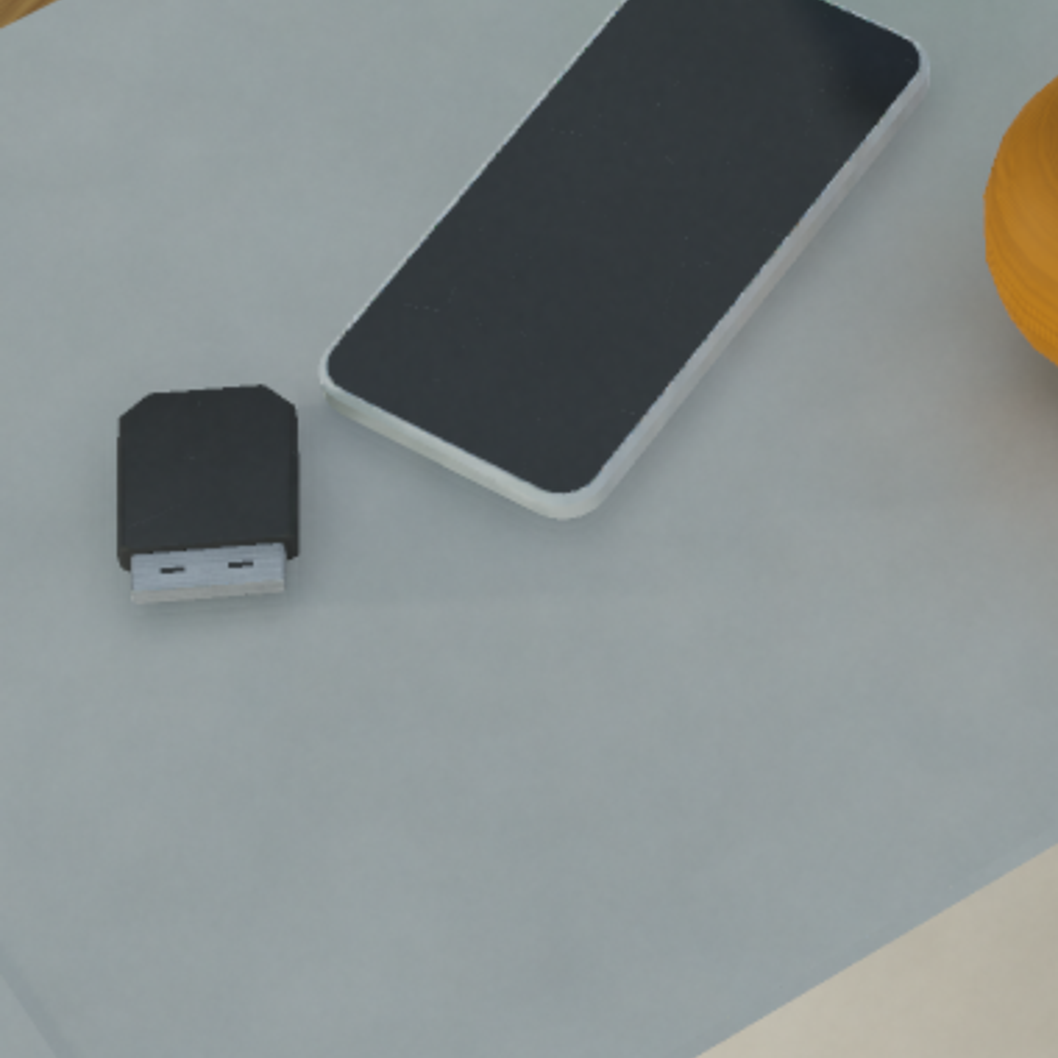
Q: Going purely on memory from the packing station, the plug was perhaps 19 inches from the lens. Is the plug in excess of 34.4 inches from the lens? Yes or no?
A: yes
